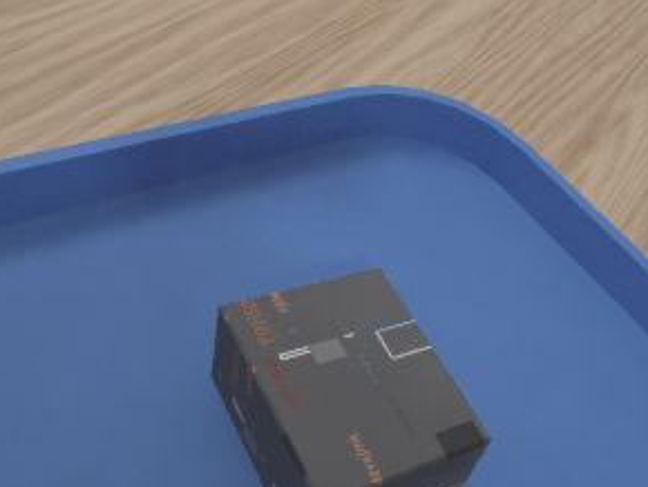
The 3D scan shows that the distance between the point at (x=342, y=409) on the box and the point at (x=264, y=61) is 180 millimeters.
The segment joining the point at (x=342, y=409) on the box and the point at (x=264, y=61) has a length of 180 millimeters.
